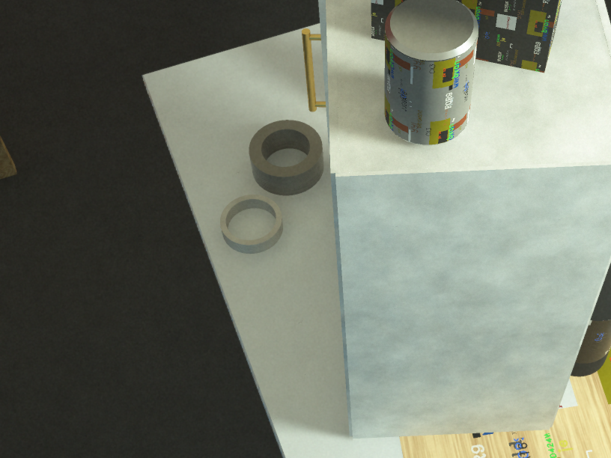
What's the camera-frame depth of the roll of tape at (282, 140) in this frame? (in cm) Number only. 154.5
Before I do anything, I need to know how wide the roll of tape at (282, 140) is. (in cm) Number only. 11.1
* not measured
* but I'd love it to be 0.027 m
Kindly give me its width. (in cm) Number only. 11.1
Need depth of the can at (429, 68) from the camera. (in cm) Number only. 74.9
